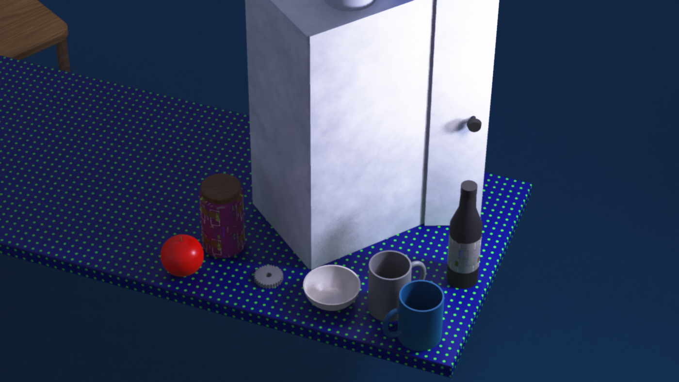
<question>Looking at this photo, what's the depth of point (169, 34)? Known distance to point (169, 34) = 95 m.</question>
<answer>About 4.85 m, going by the photo. Is 95 m a typo?</answer>
